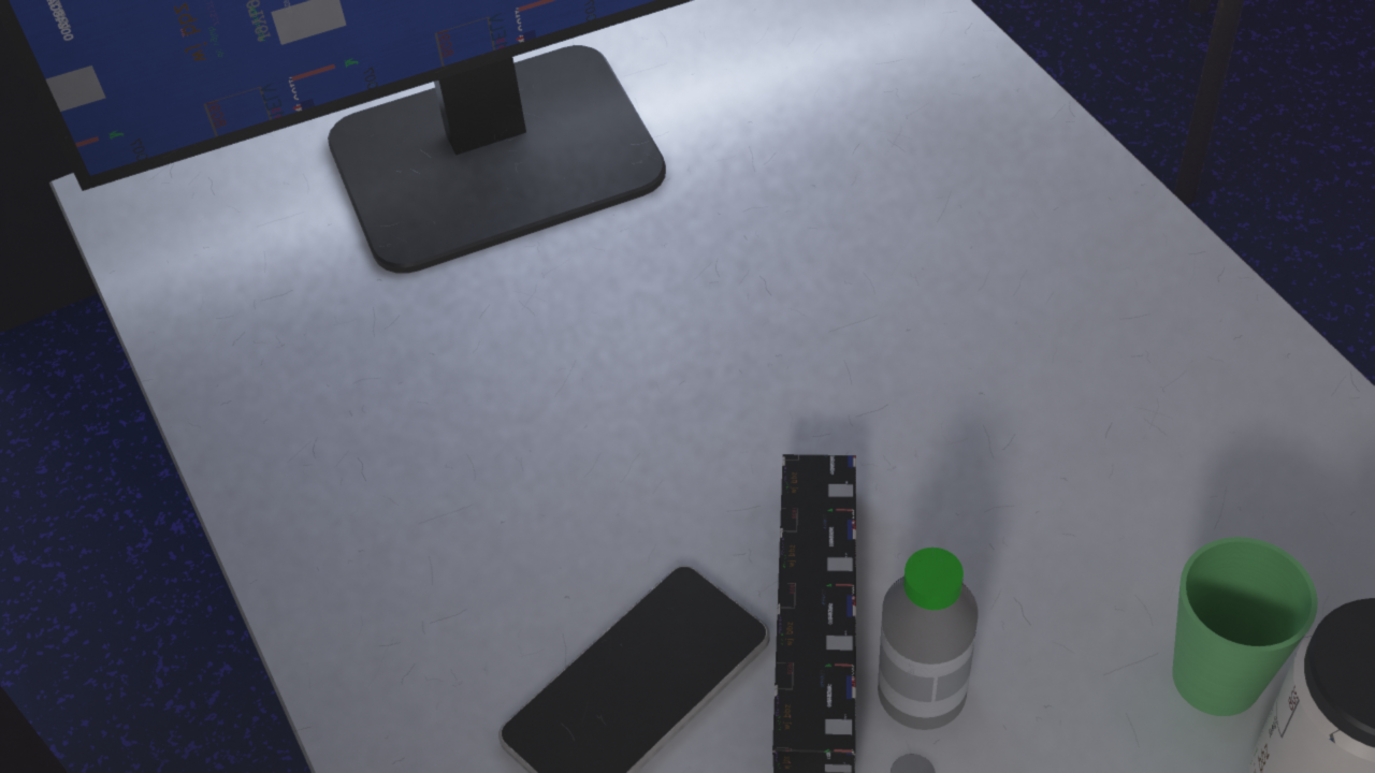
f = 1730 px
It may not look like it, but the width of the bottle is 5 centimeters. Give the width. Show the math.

True span = 5.0 cm (as stated)
Answer: 5.0 cm
